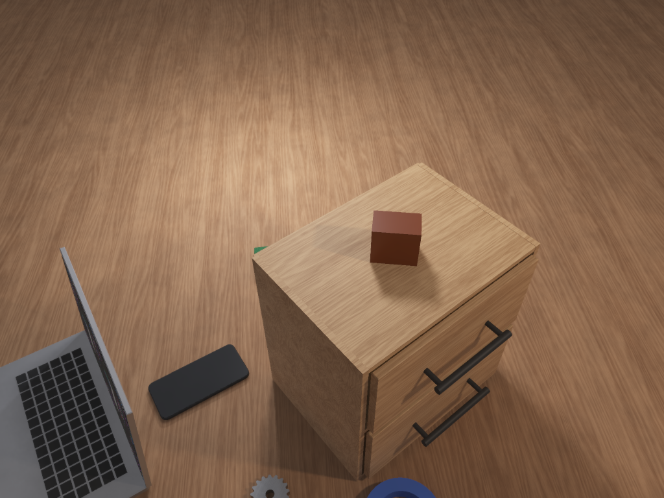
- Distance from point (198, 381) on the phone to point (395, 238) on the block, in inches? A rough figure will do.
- About 19 inches
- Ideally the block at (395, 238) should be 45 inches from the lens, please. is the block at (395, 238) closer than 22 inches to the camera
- No
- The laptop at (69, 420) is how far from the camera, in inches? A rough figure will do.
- About 36 inches
